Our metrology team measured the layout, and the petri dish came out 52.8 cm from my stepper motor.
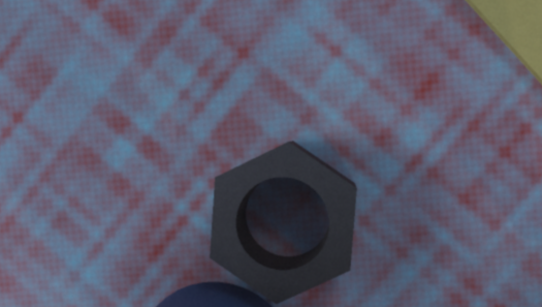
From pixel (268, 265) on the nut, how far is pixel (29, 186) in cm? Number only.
5.4

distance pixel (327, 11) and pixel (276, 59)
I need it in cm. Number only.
1.4

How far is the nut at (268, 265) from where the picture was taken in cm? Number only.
12.3

